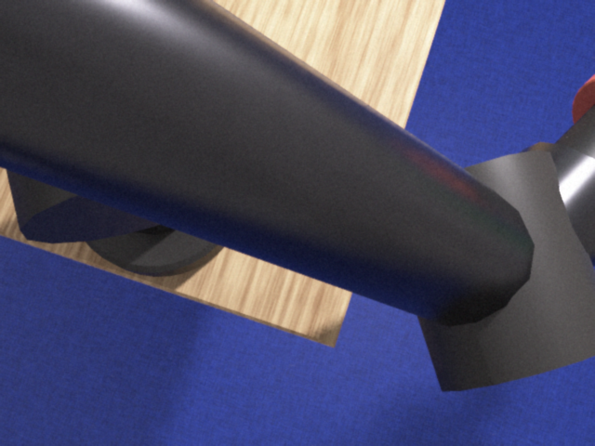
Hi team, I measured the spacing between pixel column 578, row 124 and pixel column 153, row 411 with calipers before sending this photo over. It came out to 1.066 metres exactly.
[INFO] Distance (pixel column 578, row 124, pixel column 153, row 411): 1.066 metres
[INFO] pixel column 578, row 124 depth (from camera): 0.398 metres
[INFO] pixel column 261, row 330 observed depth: 1.31 metres
